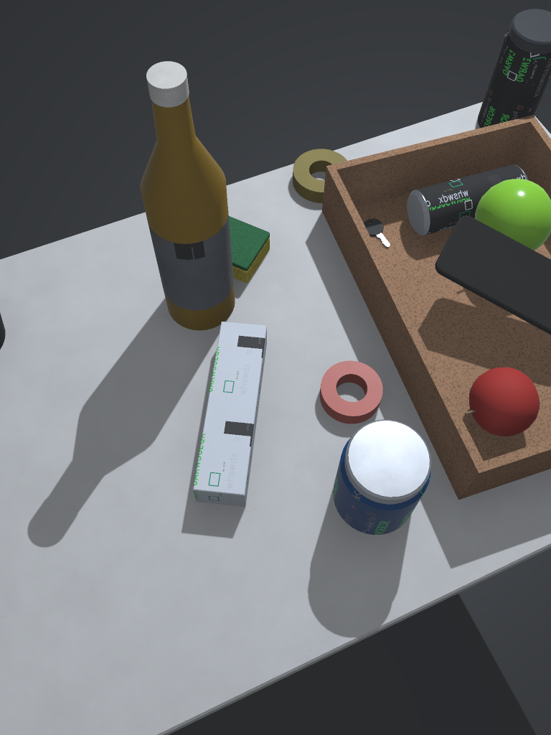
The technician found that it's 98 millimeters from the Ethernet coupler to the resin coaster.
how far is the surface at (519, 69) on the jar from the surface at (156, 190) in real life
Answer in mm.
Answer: The distance is about 480 millimeters.
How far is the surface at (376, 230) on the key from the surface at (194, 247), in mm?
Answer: Somewhere around 273 millimeters.
